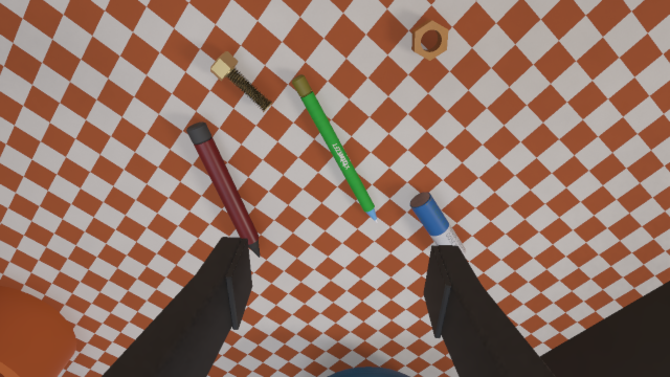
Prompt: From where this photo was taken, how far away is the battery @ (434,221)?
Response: Maybe 22.3 centimeters.

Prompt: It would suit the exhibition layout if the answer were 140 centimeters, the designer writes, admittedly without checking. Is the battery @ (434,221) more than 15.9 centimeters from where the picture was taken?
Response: Yes

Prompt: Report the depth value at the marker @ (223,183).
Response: Close to 21.7 centimeters.

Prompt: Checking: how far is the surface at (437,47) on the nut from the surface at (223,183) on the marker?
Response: Looks like 13.9 centimeters.

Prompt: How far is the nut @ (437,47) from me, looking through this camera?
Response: That's 18.4 centimeters.

